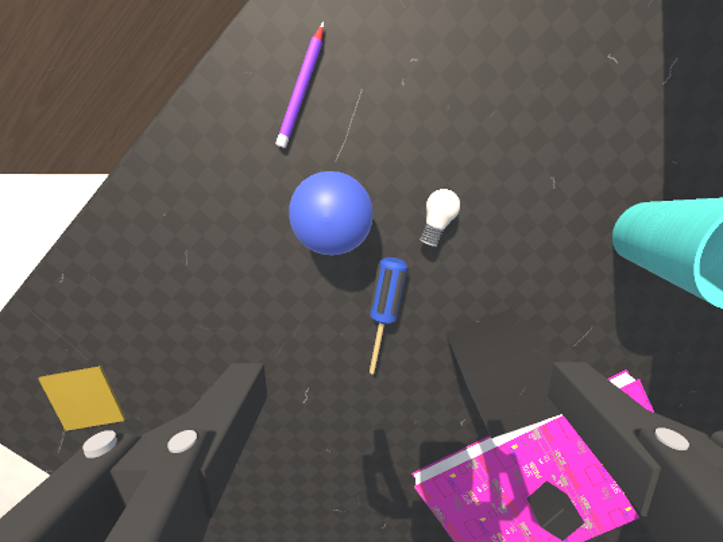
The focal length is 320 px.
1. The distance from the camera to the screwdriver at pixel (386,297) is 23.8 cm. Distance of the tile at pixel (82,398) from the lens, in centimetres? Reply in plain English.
That's 29.6 cm.
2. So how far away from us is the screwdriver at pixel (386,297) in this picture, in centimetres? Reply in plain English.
Using the given value, 23.8 cm.
